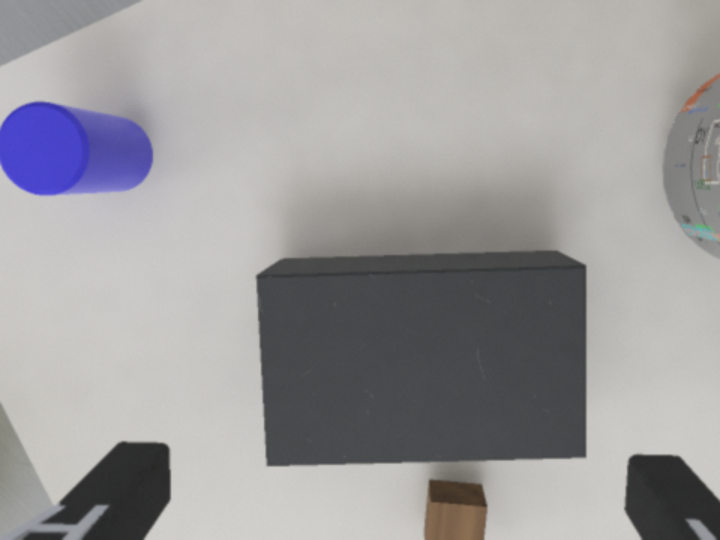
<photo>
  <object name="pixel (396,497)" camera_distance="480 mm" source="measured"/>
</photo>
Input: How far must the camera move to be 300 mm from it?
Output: 180 mm
